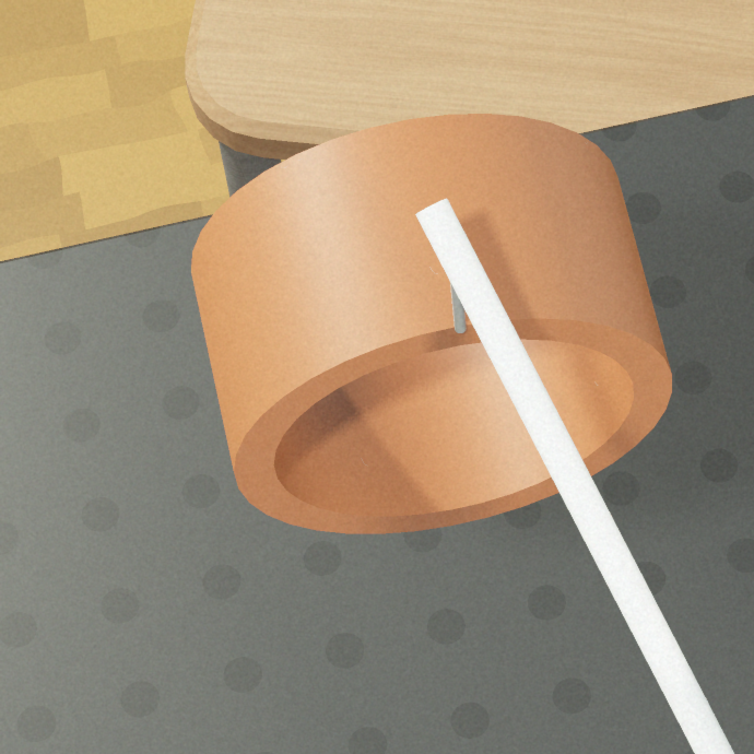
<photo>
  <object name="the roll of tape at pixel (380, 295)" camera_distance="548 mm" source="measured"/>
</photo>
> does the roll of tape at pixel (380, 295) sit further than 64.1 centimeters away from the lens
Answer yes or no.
no
